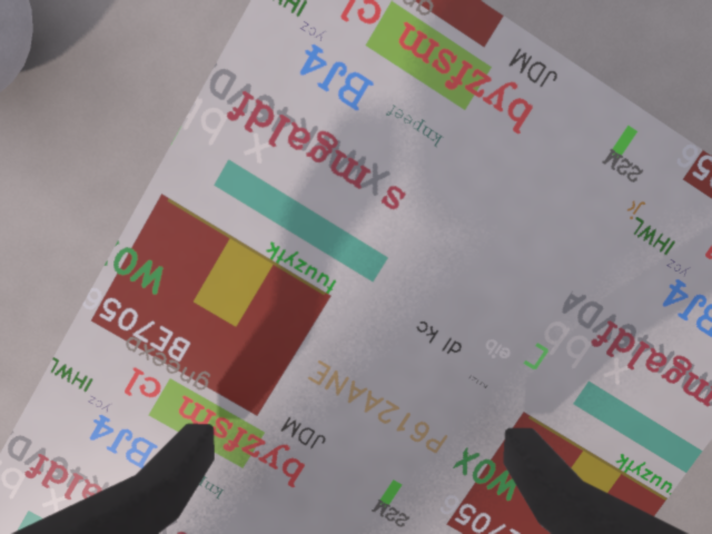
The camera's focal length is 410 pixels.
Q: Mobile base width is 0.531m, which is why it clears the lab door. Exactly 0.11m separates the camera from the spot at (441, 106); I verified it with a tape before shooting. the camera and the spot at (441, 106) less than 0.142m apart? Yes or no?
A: yes
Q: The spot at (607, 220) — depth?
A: 0.114m
